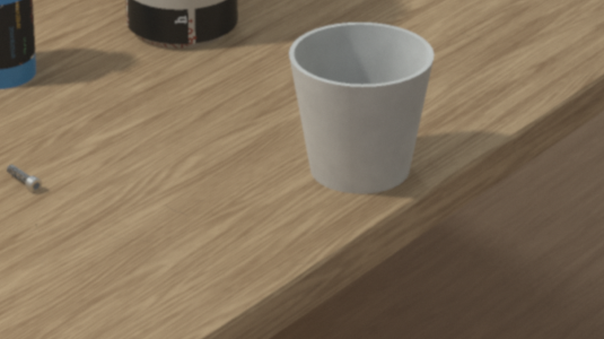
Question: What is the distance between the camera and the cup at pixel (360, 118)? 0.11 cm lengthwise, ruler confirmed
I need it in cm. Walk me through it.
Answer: 0.11 cm can't be right, so I'll go by the picture.
Actual size: about 11.2 cm
Edges: (361, 23), (361, 192)
Size in the image = 192 - 23 = 169 px
Focal length: about 2330 px
Depth = focal length * actual size / size in the image = 2330 * 11.2 / 169 = 154.4 cm
